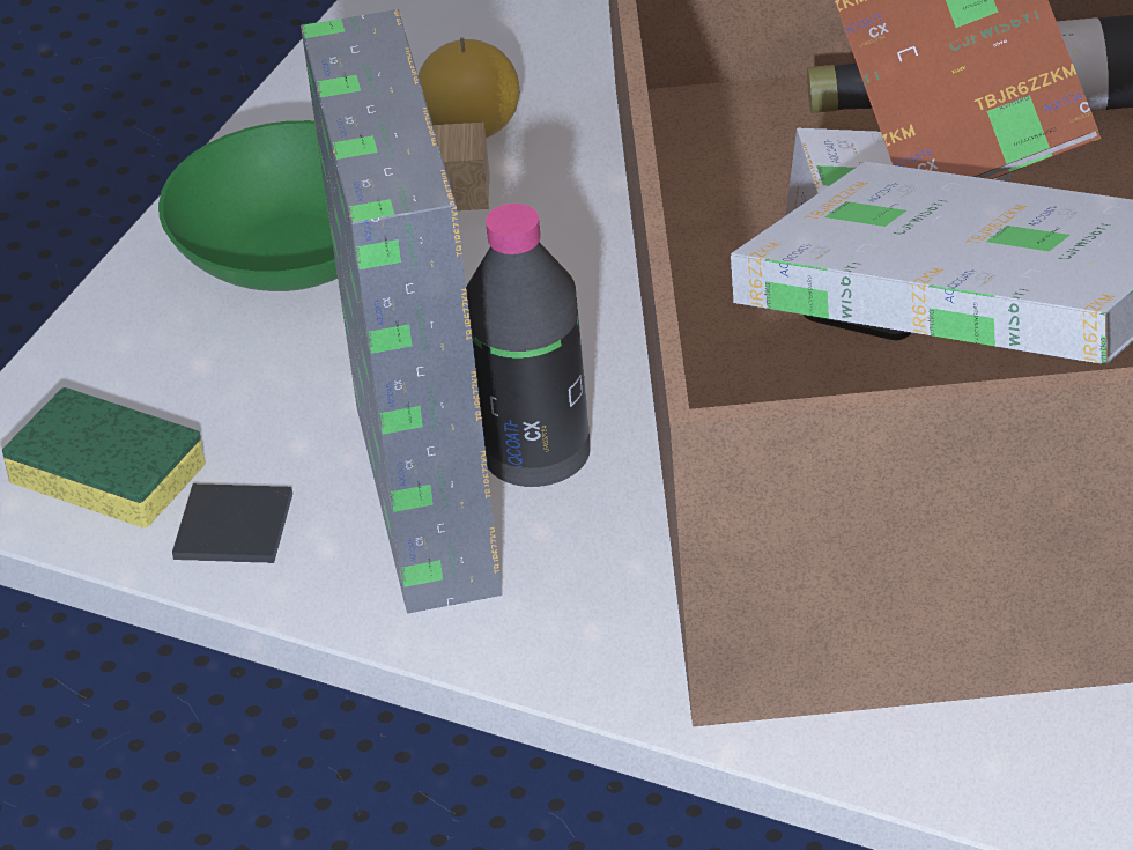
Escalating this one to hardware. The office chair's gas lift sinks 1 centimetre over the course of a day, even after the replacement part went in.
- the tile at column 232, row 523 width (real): 6 centimetres
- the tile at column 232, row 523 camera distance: 220 centimetres
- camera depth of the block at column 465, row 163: 240 centimetres
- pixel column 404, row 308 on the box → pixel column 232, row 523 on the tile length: 26 centimetres
